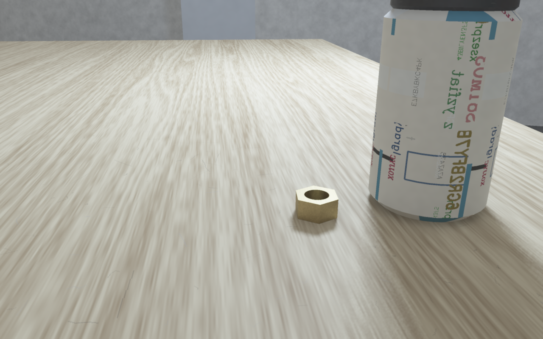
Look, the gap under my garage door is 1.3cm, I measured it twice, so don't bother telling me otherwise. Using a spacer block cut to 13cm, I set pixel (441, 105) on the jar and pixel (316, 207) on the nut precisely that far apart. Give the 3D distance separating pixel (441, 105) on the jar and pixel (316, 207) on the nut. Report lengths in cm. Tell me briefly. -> I get 13cm.
